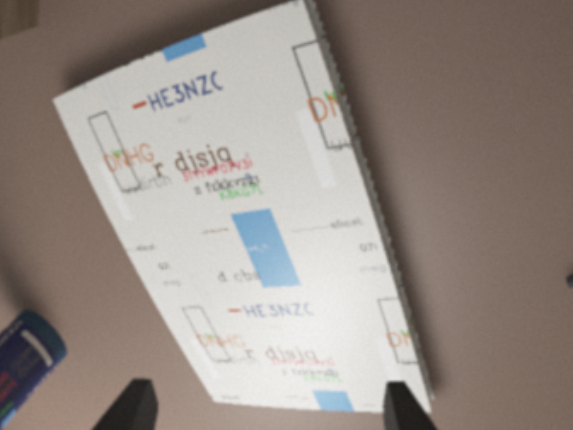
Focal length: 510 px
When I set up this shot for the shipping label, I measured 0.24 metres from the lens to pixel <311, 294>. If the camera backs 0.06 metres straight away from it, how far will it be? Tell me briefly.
Going by the figure you gave, it's 0.3 metres.
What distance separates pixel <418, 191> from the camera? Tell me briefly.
0.2 metres.
